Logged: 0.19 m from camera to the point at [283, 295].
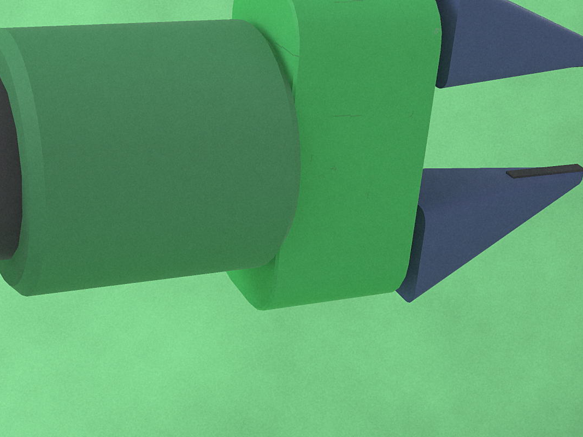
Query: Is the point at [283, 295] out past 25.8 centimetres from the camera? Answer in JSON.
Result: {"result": false}
